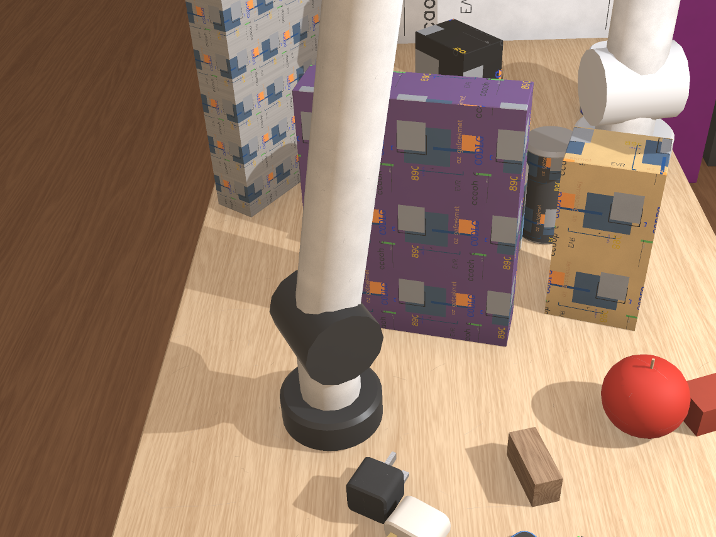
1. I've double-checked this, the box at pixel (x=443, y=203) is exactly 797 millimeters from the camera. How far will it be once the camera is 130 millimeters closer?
Going by the figure you gave, it's 667 millimeters.
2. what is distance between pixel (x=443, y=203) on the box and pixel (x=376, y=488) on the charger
It comes to 261 millimeters.
